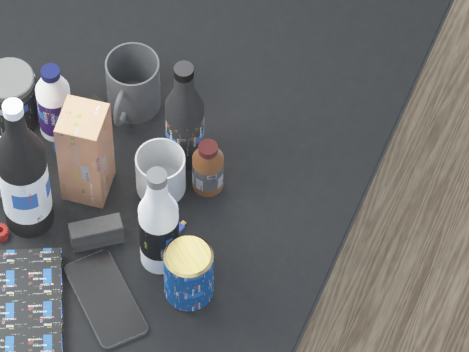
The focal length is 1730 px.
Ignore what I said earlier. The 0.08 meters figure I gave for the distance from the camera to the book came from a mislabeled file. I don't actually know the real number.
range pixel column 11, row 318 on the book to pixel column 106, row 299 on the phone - 0.15 meters
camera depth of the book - 2.58 meters
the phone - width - 0.08 meters
